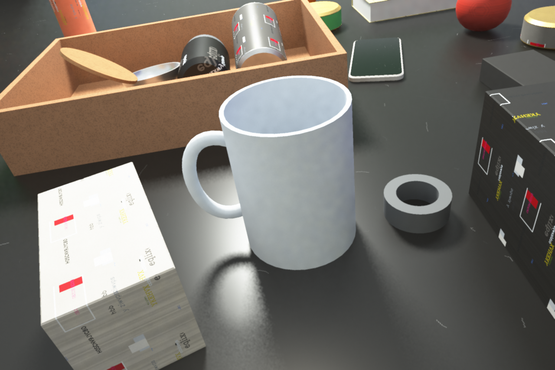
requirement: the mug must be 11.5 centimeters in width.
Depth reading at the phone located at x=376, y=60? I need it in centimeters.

58.6 centimeters

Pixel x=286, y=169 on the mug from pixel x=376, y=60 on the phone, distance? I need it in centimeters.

38.6 centimeters

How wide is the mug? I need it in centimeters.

12.1 centimeters

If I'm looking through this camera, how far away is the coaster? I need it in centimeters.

50.7 centimeters

